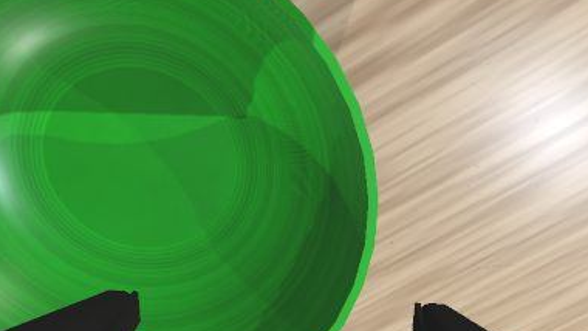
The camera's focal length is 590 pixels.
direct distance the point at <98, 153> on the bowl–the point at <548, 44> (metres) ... 0.17
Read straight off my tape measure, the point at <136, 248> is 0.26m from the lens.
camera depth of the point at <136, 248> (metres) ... 0.26
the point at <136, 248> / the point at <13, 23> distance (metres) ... 0.1
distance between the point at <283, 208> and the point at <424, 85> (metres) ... 0.08
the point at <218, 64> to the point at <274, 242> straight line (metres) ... 0.07
